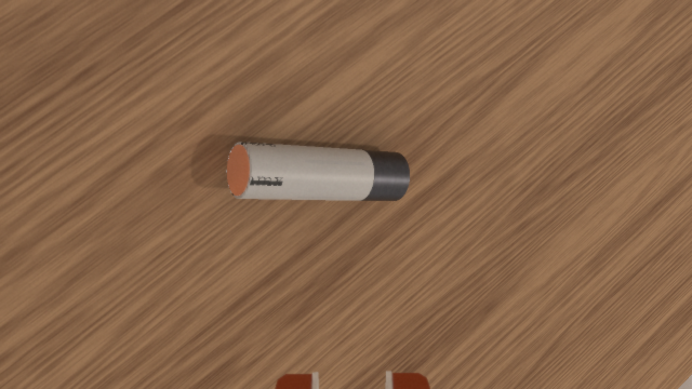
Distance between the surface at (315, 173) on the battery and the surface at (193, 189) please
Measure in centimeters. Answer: around 3 cm
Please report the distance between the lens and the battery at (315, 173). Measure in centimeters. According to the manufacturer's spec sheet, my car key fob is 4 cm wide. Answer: around 18 cm
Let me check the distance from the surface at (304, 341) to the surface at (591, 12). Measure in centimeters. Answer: around 14 cm
